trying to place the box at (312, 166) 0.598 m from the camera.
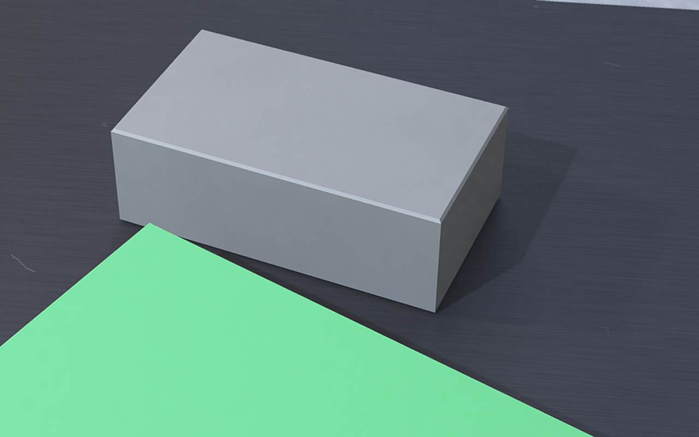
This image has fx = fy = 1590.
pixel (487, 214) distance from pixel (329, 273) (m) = 0.058
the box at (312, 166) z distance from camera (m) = 0.46
